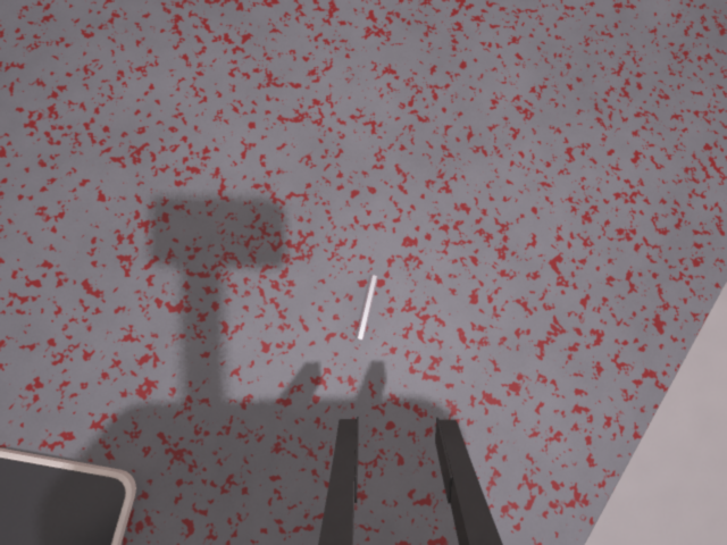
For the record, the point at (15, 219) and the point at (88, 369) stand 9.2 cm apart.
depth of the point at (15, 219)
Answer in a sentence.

The depth at the point at (15, 219) is 23.8 cm.

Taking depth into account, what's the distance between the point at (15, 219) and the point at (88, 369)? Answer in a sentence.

Measured point to point, the point at (15, 219) and the point at (88, 369) are 9.2 cm apart.

